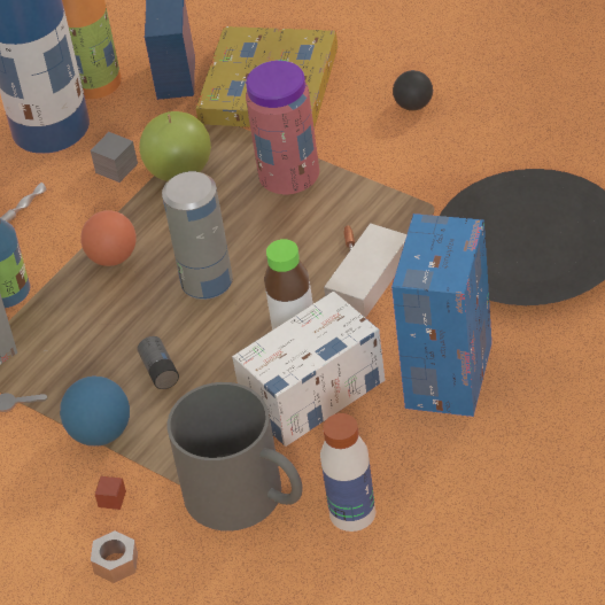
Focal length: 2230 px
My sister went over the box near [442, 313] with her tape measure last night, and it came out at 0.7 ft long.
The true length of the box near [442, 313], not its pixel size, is 0.7 ft.
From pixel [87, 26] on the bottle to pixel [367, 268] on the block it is 1.6 ft.
